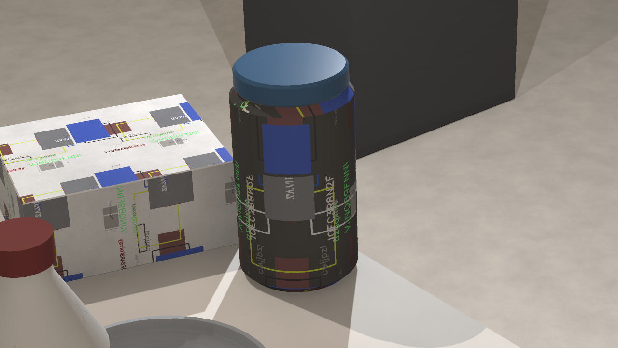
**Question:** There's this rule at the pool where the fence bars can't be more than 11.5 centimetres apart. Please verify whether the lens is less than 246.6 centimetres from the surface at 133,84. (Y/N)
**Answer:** N.

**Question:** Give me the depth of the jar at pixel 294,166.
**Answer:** Roughly 87.4 centimetres.

